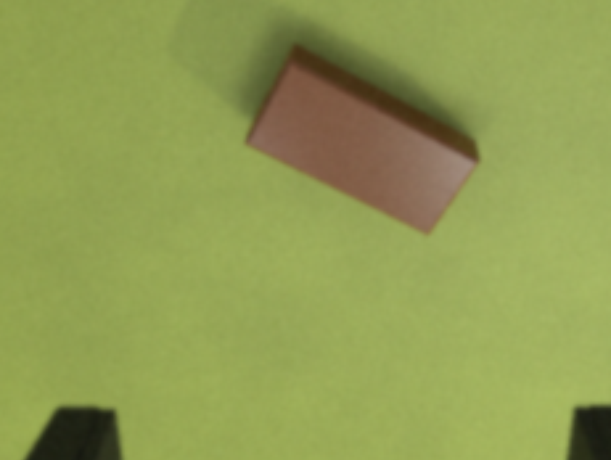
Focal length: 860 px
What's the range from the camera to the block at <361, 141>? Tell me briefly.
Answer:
22.2 centimetres from the camera.
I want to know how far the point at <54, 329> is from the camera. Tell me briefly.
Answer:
About 27.9 centimetres.
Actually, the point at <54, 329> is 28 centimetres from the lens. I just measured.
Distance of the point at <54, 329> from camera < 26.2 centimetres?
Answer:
nope
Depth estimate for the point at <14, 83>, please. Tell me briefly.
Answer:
The depth is 23.9 centimetres.
